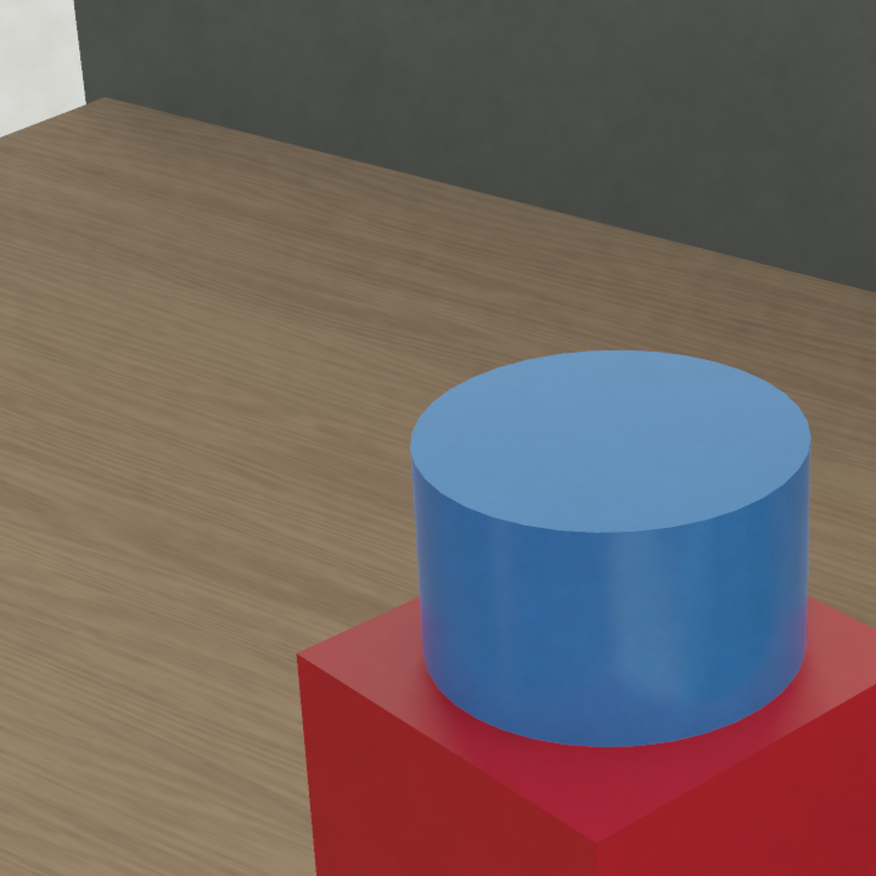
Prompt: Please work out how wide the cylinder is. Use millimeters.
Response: roughly 39 millimetres

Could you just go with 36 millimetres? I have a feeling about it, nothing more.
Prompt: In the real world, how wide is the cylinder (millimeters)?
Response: roughly 39 millimetres

